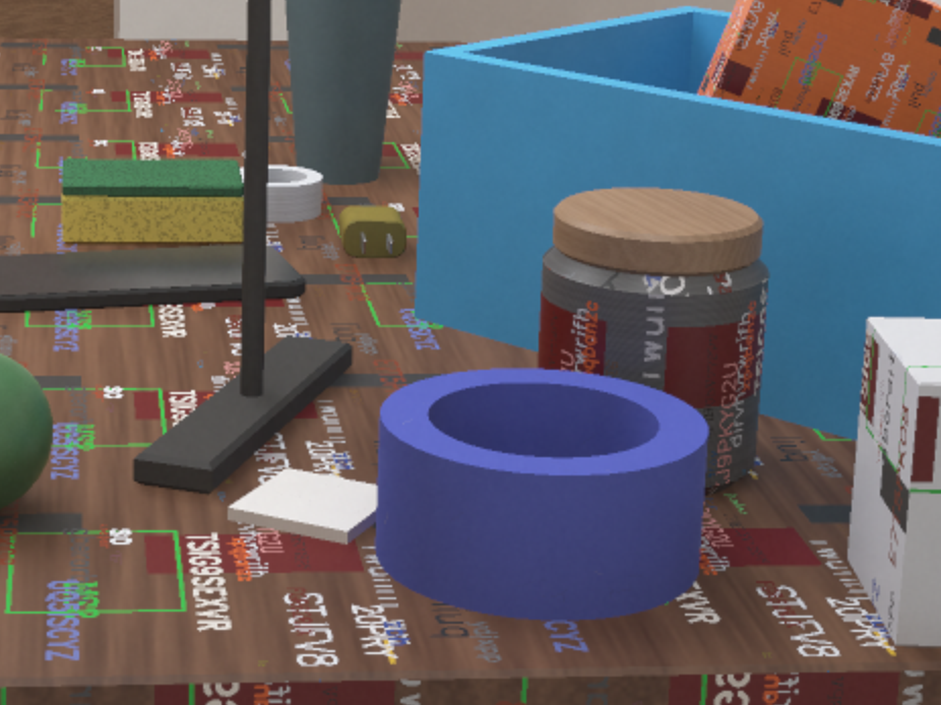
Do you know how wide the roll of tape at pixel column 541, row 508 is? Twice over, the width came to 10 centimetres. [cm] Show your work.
Physical size = 10.0 cm (your figure)
So the width is 10.0 cm.
